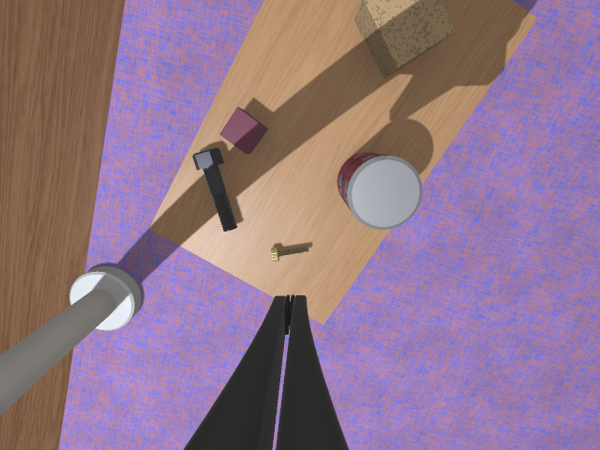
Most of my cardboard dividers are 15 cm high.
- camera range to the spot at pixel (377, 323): 48 cm
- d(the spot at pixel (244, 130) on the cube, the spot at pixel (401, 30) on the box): 19 cm
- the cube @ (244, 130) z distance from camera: 37 cm
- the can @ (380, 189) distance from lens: 32 cm
